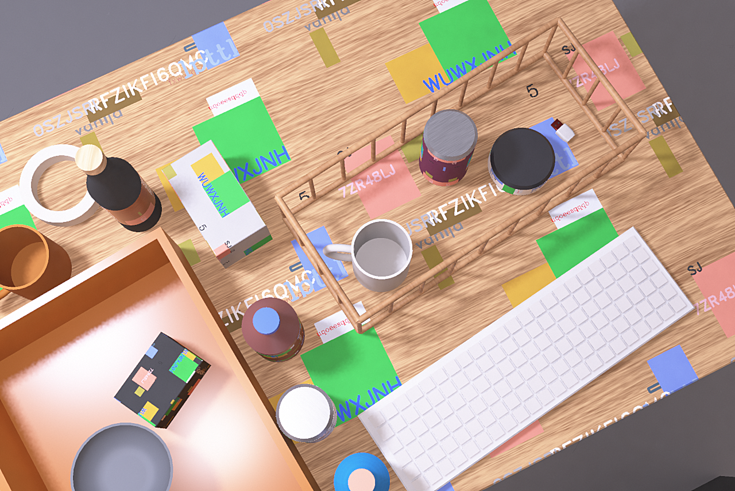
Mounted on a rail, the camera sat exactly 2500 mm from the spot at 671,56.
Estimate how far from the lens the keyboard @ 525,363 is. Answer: ~1495 mm
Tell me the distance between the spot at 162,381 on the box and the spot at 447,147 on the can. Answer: ~554 mm
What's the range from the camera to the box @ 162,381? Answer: ~1427 mm
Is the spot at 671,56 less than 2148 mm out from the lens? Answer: no
